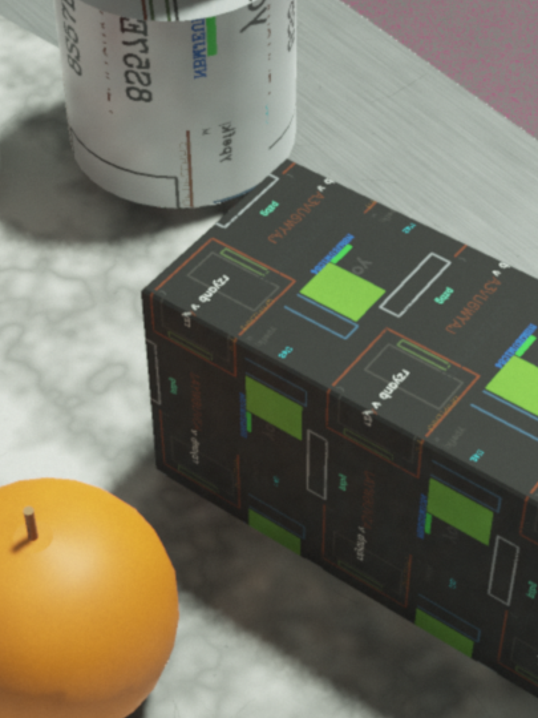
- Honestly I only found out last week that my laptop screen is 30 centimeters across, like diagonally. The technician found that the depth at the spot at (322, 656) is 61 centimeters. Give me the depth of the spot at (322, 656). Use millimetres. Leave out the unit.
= 610
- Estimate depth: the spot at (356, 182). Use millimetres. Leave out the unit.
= 787
